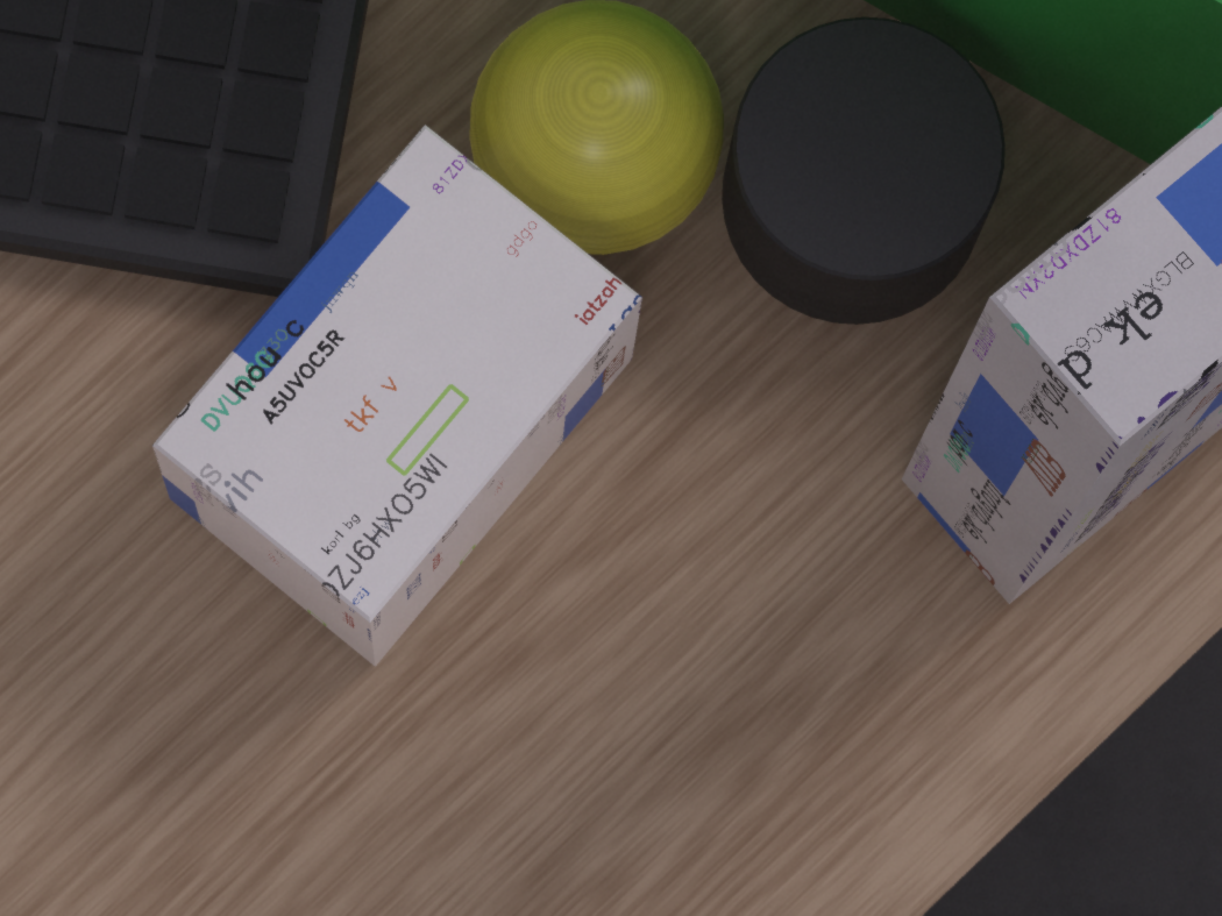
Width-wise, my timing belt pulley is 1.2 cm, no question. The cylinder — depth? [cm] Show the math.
Real size: about 5.8 cm
Opposite edges: (732, 138), (992, 203)
Size in the image = sqrt((992 - 732)^2 + (203 - 138)^2) = 268 px
Focal length: about 4650 px
Distance = focal length * real size / size in the image = 4650 * 5.8 / 268 = 100.6 cm
